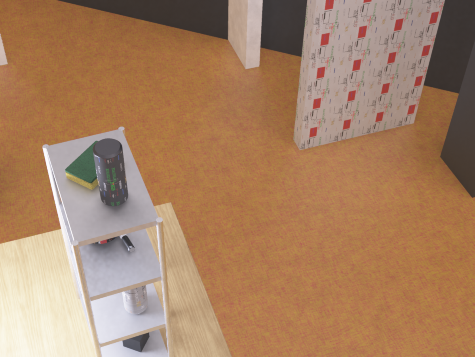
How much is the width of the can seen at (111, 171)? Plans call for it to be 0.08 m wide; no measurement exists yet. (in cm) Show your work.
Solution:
Depth ≈ 135.2 cm
Endpoints: (96, 174), (125, 170)
Span in the image = sqrt((125 - 96)^2 + (174 - 170)^2) = 29 px
Focal length ≈ 740 px
Physical span = depth * span in the image / focal length = 135.2 * 29 / 740 = 5.3 cm
